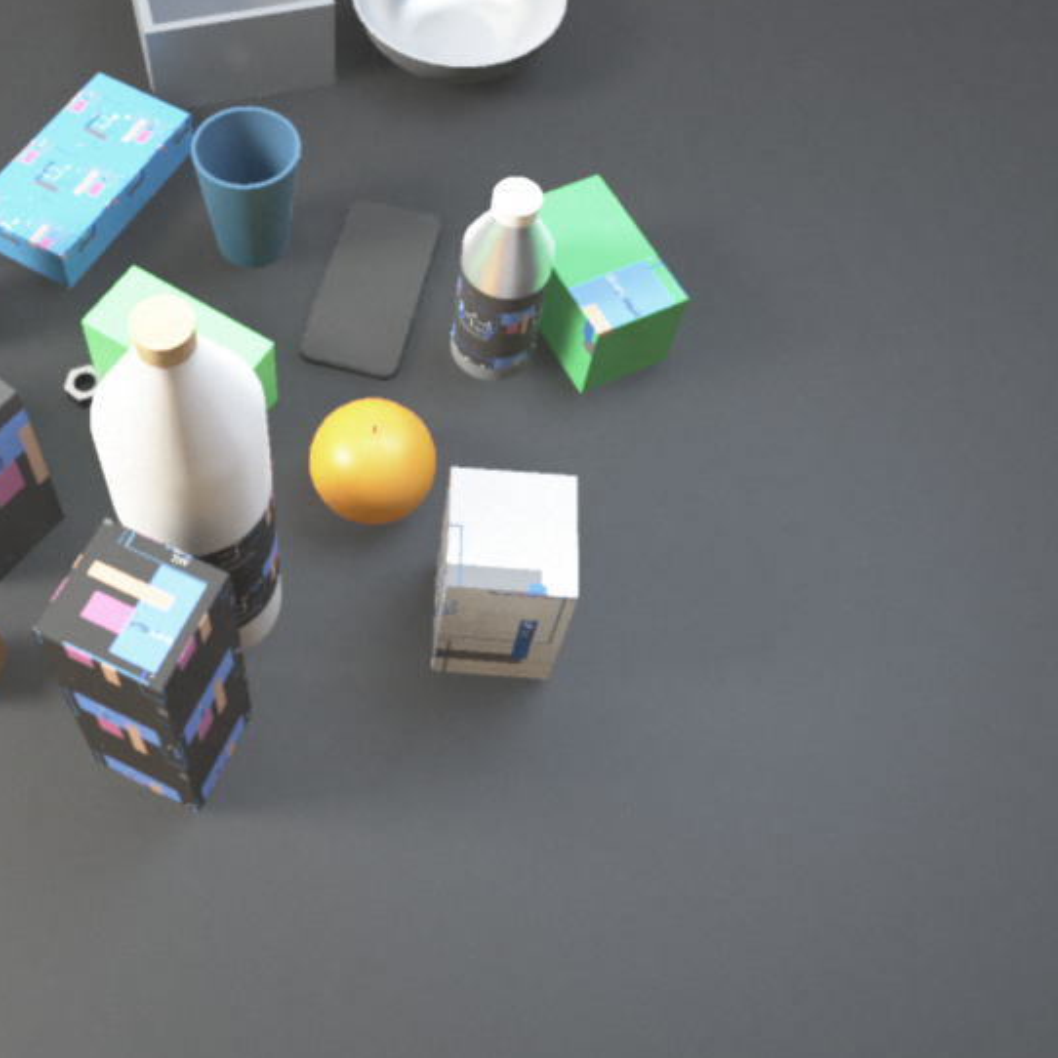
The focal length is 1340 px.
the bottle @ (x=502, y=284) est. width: 5.5 cm
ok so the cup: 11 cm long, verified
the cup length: 11 cm
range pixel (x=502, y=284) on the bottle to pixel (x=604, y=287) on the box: 8.4 cm
